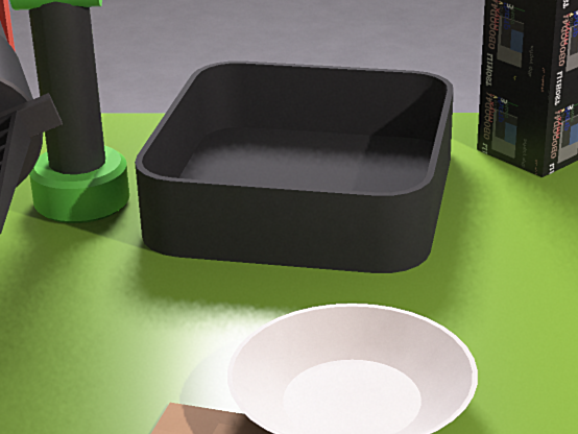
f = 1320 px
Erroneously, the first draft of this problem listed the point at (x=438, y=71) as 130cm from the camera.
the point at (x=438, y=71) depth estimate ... 286.8cm
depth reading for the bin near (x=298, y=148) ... 109cm
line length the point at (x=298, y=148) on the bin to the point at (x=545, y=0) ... 23.6cm
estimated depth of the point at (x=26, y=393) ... 80.5cm
